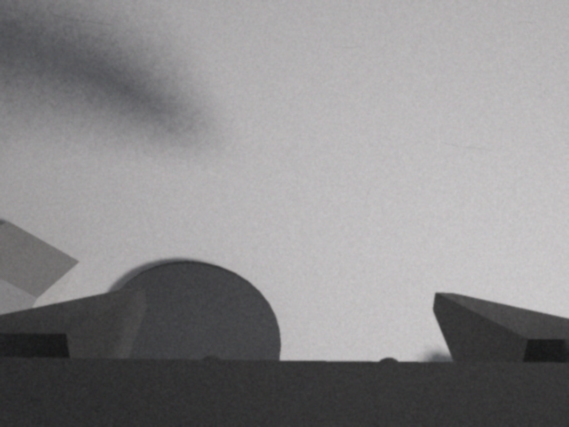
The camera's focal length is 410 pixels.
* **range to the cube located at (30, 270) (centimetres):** 18.6
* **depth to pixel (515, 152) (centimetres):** 20
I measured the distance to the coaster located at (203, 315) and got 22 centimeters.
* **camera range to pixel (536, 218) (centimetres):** 21.1
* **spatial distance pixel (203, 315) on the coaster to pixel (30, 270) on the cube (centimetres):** 8.5
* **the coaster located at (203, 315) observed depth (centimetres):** 22
